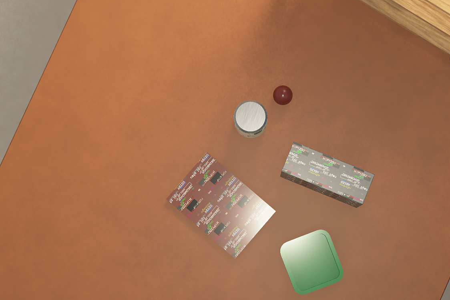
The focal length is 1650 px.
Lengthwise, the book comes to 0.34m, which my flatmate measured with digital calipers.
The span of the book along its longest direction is 0.34m.
